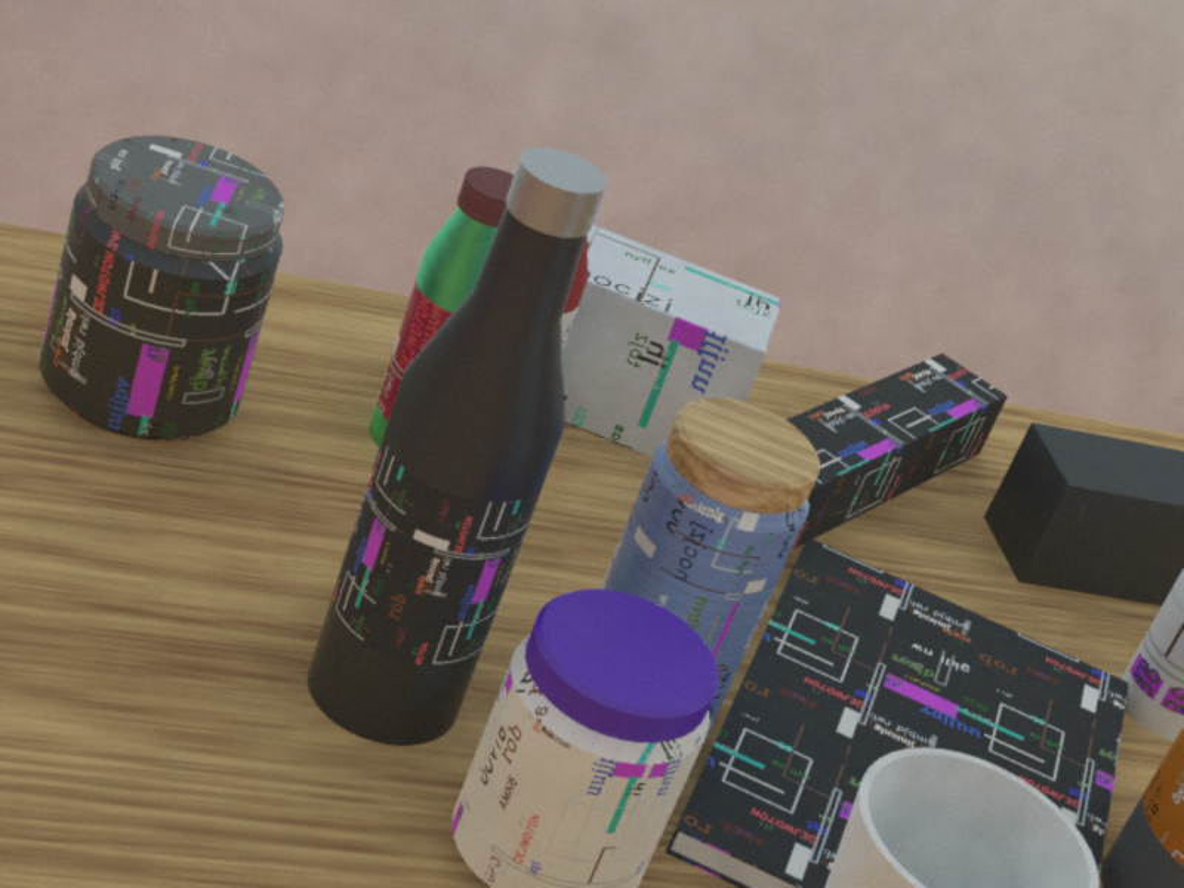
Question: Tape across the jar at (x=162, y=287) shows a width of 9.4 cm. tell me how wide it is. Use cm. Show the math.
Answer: Real size ≈ 9.4 cm (your figure)
Answer: 9.4 cm
